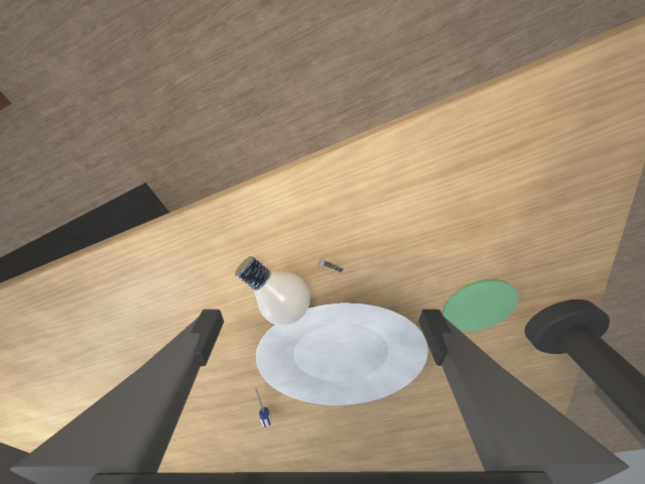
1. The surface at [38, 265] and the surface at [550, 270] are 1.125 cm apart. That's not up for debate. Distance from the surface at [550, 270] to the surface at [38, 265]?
It looks closer to 1.125 m, so I'd double-check that 1.125 cm.
